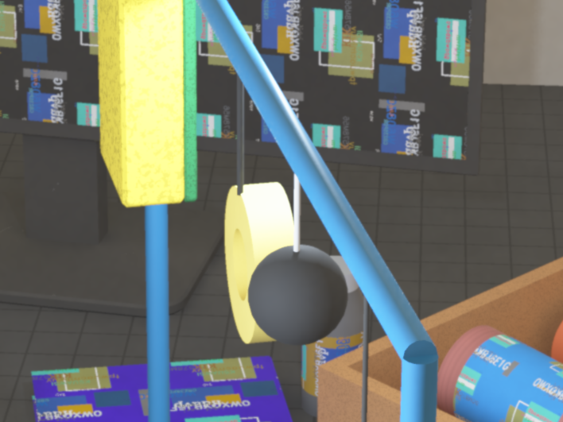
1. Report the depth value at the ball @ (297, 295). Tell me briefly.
About 1017 mm.
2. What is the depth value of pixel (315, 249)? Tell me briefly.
Depth: 1031 mm.
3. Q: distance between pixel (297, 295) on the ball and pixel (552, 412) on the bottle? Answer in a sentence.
I get 535 mm.
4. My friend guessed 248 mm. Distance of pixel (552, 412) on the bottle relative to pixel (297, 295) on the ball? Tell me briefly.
~535 mm
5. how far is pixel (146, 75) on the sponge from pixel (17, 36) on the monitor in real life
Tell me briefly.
Roughly 638 mm.
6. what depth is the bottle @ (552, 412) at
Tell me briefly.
1523 mm from the camera.
